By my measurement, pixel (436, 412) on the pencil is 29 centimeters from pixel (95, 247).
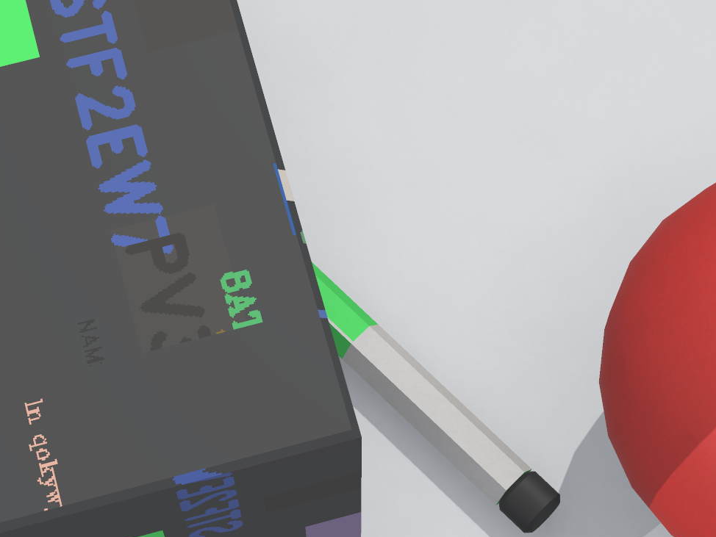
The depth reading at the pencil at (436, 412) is 57.4 centimeters.
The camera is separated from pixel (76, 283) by 28.9 centimeters.
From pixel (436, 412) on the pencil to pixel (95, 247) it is 29 centimeters.
